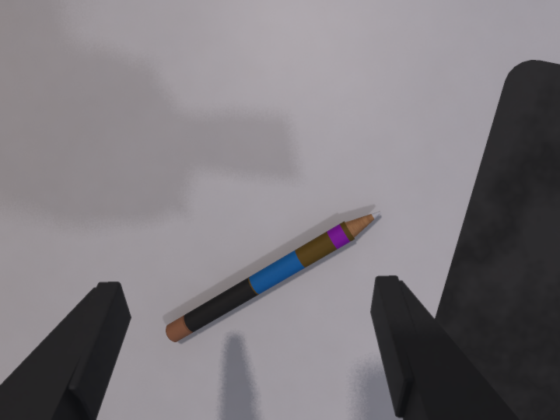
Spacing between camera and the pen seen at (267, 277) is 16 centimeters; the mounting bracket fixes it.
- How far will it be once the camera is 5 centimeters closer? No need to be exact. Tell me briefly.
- Going by the figure you gave, it's 11 centimeters.
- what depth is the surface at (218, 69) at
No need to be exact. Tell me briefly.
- The surface at (218, 69) sits 17 centimeters from the camera.
